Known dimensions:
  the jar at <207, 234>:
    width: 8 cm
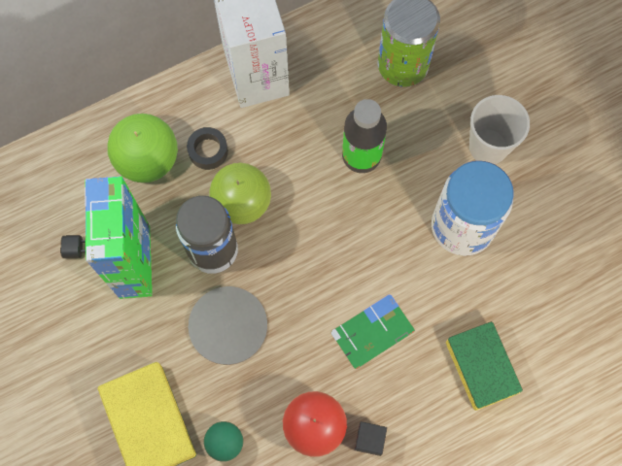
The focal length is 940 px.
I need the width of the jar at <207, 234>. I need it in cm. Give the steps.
True size = 8.0 cm (given)
No estimate is needed, so the answer is 8.0 cm.
